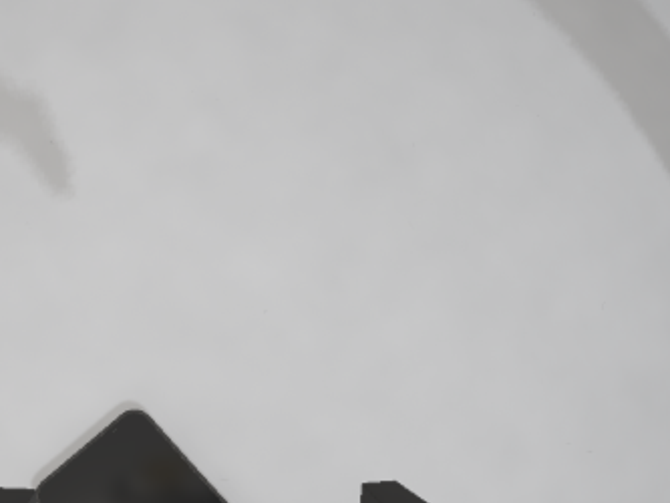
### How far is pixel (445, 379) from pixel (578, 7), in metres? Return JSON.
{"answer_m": 0.312}

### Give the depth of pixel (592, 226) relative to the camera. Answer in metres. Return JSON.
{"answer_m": 0.426}

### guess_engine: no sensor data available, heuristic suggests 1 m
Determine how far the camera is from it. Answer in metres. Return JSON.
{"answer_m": 0.426}

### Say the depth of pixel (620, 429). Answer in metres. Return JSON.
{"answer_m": 0.388}

